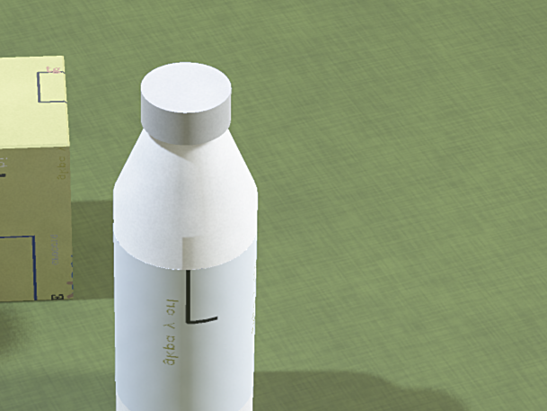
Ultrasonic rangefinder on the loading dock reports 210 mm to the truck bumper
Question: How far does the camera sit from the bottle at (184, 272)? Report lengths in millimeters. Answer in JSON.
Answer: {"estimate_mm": 991}

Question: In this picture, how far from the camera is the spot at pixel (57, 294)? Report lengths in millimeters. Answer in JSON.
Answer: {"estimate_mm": 1110}

